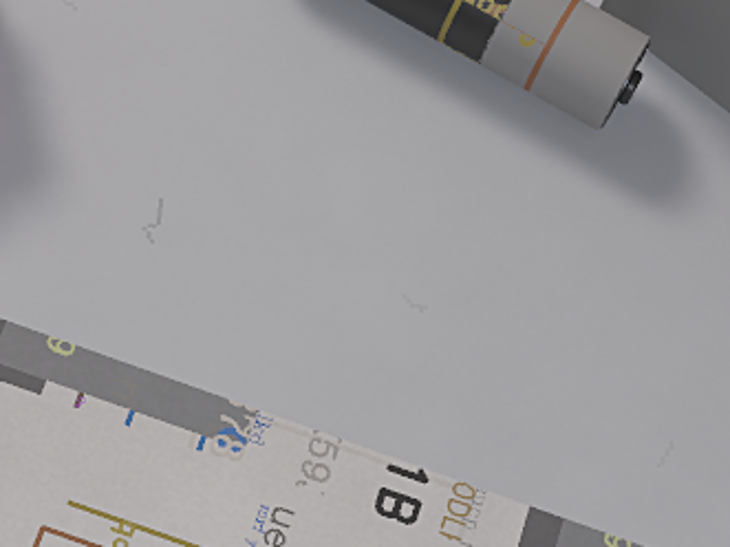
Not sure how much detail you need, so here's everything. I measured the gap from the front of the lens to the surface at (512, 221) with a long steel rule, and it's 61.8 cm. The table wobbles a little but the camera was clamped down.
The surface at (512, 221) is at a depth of 61.8 cm.
